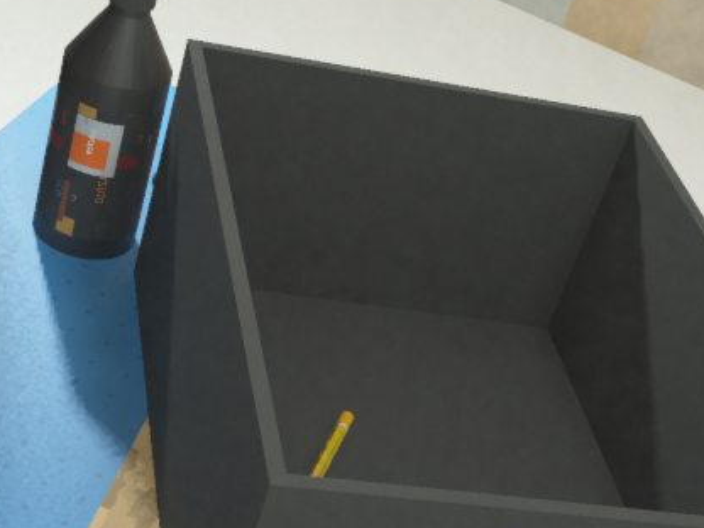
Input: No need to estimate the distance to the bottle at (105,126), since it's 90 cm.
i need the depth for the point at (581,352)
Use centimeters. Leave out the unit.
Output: 96.3
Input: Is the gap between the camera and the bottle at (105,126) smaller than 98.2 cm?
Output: yes
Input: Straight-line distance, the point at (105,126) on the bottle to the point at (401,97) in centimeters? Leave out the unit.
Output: 16.5
